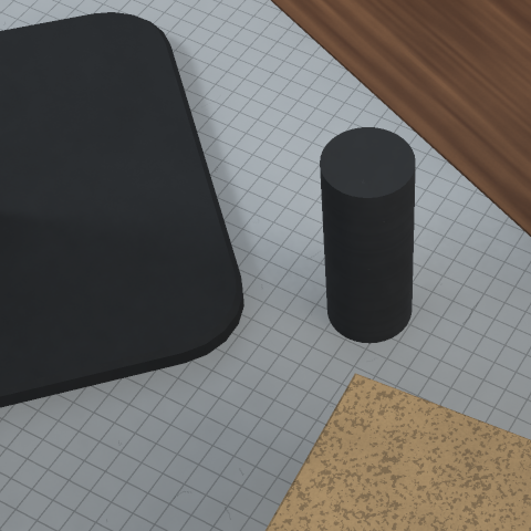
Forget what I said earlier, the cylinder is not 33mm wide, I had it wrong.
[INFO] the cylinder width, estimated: 28mm
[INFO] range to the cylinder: 455mm
